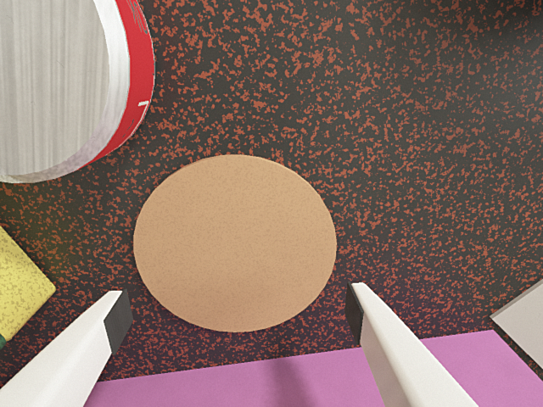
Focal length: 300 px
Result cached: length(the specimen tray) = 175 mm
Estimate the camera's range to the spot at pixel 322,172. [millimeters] 142 millimetres, roughly.
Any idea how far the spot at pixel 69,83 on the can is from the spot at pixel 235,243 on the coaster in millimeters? Approximately 91 millimetres.
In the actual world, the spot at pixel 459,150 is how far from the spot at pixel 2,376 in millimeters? I get 278 millimetres.
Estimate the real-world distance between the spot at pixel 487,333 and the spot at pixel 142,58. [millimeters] They're about 231 millimetres apart.
